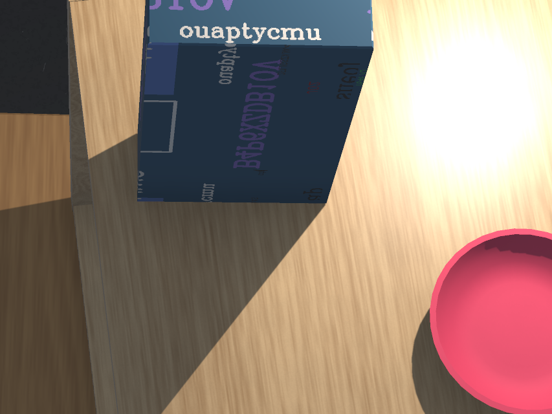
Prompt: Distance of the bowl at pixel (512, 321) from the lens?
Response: 96 cm.

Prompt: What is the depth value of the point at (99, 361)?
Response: 123.4 cm.

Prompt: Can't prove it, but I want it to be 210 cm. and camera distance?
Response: 123.4 cm.

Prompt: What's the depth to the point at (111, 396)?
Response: 122.6 cm.

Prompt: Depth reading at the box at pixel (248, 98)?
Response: 85.8 cm.

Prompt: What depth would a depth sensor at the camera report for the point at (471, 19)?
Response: 102.3 cm.

